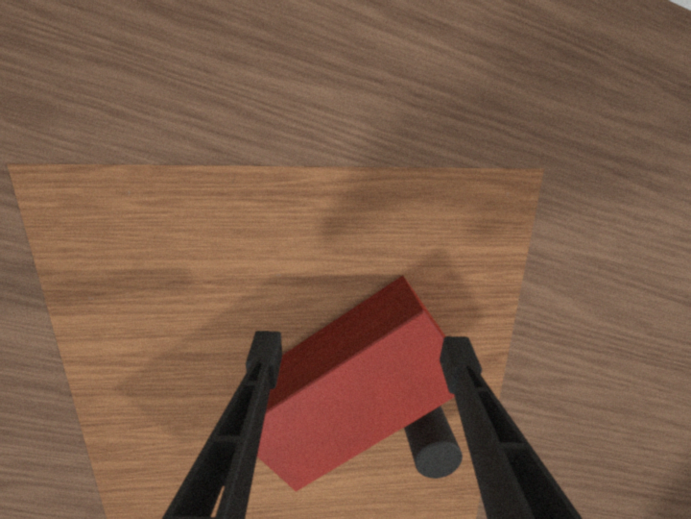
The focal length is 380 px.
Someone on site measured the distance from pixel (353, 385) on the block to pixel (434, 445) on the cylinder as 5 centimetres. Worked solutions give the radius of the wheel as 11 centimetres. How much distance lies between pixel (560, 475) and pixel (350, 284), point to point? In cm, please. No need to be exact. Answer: 17 centimetres
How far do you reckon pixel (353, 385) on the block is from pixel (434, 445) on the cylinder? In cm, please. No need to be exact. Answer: 5 centimetres, going by the figure you gave.
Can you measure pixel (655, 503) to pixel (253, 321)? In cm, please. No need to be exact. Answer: It comes to 27 centimetres.
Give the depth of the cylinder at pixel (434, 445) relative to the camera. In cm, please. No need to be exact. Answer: Depth: 16 centimetres.
